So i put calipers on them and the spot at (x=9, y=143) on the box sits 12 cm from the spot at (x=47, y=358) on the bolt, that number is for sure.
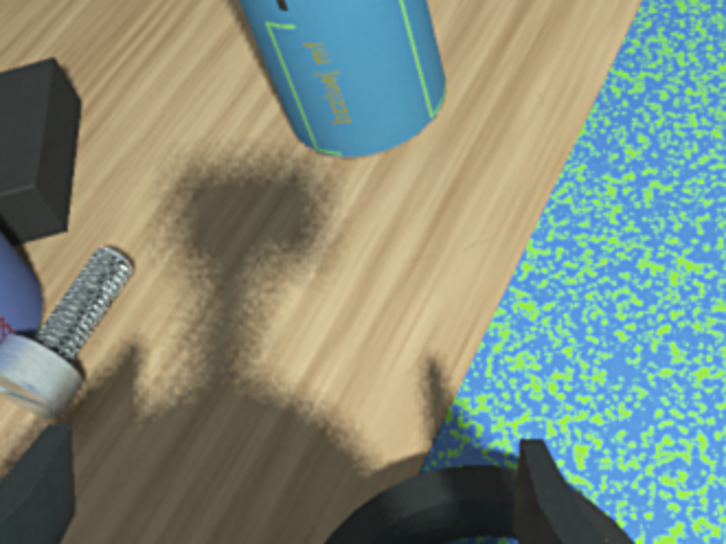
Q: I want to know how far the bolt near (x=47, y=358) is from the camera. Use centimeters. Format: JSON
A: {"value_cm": 34.6}
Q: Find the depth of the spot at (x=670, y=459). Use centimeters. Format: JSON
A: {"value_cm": 30.3}
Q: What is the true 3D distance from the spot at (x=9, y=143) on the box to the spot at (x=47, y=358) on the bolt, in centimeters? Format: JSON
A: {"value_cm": 12}
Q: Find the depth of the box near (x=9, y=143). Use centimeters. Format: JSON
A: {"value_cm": 41.9}
